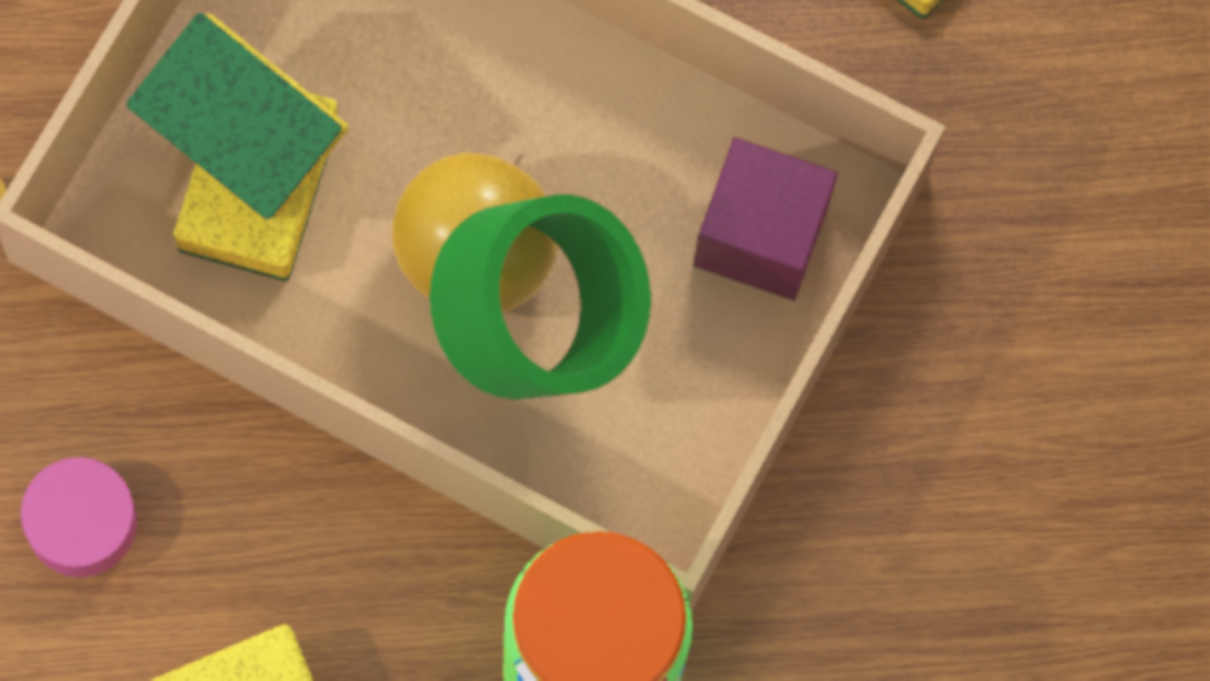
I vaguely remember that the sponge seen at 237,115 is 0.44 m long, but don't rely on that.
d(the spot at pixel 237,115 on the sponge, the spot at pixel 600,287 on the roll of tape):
0.19 m
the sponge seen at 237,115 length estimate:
0.09 m
